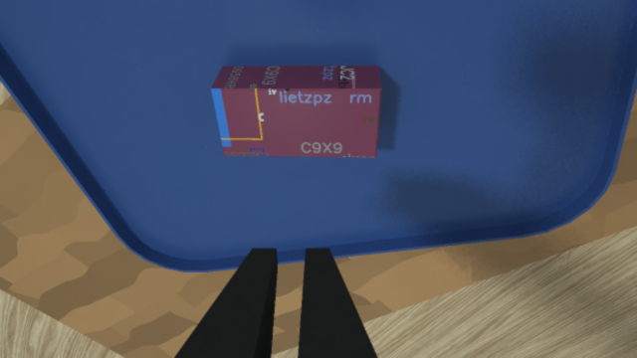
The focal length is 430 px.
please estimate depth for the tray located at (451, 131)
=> 23.8 centimetres
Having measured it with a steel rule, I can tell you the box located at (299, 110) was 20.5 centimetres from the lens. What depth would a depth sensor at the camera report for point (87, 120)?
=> 24.7 centimetres
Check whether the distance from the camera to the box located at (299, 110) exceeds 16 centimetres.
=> Yes
